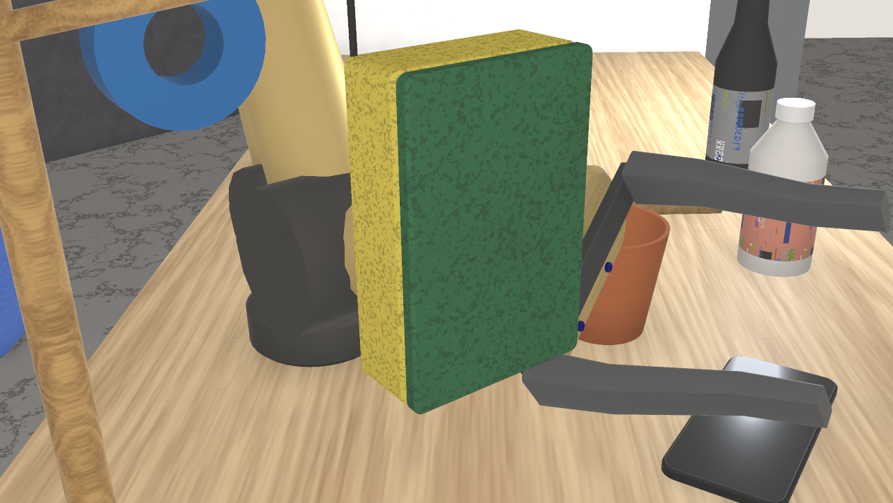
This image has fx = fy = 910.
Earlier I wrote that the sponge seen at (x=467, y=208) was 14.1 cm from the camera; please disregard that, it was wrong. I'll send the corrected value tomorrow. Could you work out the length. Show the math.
Depth ≈ 28.6 cm
Endpoints: (467, 37), (487, 386)
Span in the image = √((487 − 467)² + (386 − 37)²) = 350 px
Physical span = depth × span in the image ÷ focal length = 28.6 × 350 ÷ 910 = 11.0 cm
